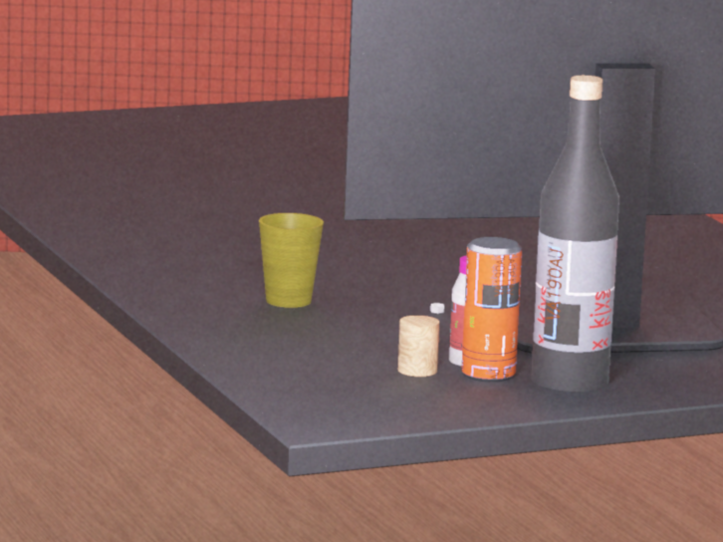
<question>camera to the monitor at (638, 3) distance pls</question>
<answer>Its depth is about 350 cm.</answer>
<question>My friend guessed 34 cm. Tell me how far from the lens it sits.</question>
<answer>Close to 350 cm.</answer>
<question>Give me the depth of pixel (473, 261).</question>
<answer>Depth: 337 cm.</answer>
